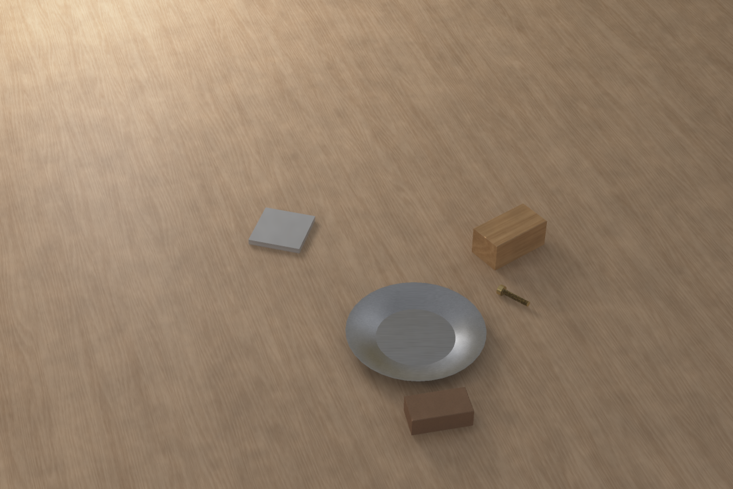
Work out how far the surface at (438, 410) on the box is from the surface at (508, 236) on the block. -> I get 35cm.
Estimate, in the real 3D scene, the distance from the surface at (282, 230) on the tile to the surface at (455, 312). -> Estimated: 31cm.
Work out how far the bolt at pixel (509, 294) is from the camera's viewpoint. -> Somewhere near 185cm.
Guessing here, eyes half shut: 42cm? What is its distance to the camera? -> Approximately 185cm.
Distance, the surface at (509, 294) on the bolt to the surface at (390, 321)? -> That's roughly 18cm.
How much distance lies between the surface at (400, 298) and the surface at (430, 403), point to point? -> Around 22cm, point to point.
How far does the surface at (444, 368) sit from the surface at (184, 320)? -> Just about 38cm.
